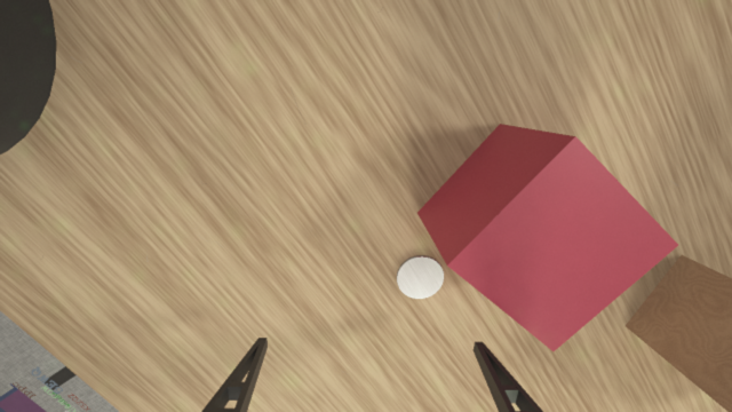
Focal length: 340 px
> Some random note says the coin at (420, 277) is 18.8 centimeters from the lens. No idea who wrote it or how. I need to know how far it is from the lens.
15.6 centimeters.
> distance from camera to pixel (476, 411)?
18.3 centimeters.
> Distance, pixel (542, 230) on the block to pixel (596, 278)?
2.5 centimeters.
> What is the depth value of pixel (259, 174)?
14.1 centimeters.
